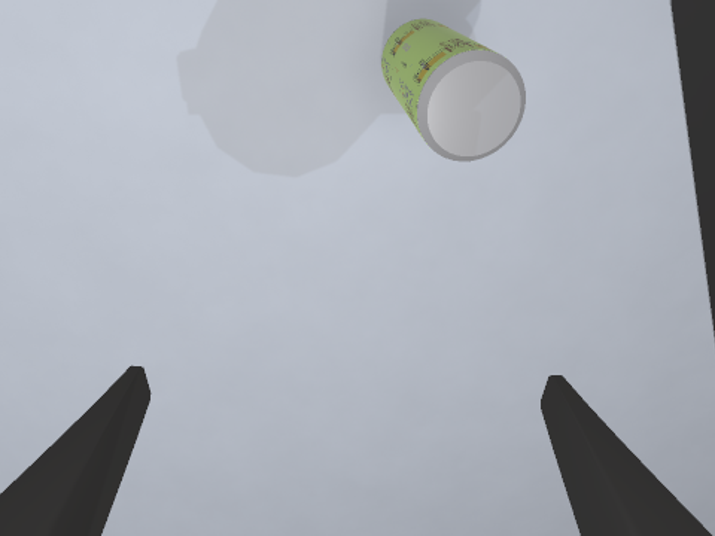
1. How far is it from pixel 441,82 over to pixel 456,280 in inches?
9.7
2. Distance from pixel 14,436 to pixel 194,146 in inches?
14.1
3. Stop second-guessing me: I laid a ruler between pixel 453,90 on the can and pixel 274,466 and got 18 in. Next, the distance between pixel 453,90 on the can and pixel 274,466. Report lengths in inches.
18
